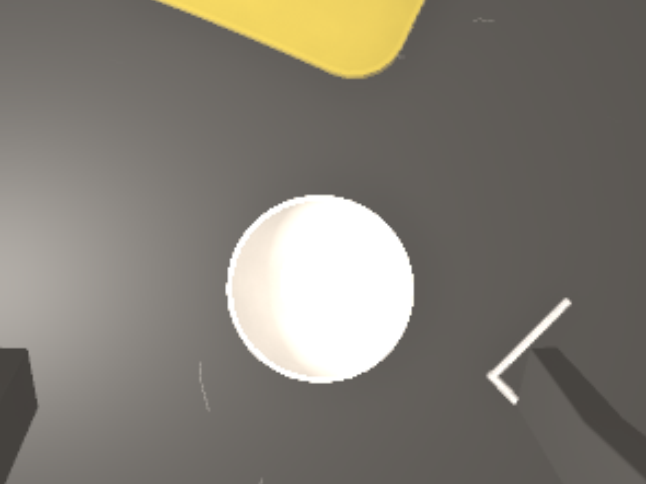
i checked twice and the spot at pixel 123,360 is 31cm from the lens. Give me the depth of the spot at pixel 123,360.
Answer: 31cm
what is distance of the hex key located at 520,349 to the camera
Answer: roughly 28.7cm
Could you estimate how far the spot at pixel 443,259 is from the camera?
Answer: roughly 29.3cm
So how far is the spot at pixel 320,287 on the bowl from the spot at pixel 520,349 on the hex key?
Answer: roughly 9.7cm
